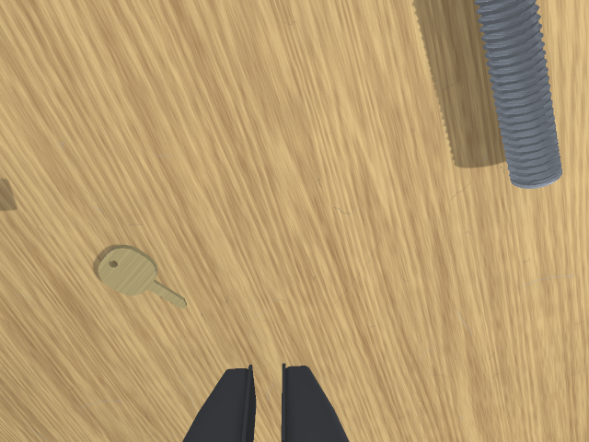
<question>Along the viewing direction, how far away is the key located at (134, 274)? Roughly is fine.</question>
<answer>23 centimetres</answer>
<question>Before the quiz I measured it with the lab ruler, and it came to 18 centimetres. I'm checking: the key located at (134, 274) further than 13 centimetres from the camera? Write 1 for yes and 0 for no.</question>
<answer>1</answer>
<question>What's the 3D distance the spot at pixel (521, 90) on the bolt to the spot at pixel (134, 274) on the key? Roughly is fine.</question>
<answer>14 centimetres</answer>
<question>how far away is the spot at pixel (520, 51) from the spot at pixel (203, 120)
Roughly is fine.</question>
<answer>9 centimetres</answer>
